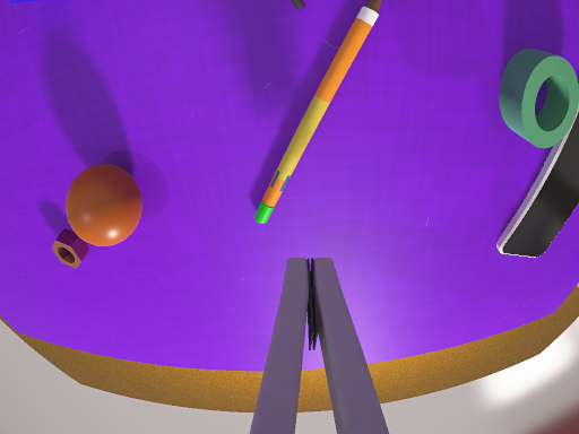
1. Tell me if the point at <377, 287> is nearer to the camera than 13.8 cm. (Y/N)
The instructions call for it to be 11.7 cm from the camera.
N.
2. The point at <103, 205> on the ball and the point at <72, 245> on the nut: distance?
~8.8 cm.
